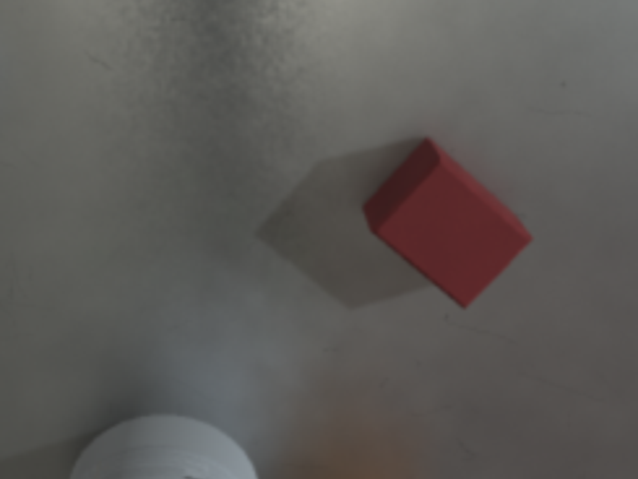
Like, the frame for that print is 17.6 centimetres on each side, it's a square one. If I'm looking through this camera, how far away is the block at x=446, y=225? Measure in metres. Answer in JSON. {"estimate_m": 0.234}
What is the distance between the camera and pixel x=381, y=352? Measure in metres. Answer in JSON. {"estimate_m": 0.265}
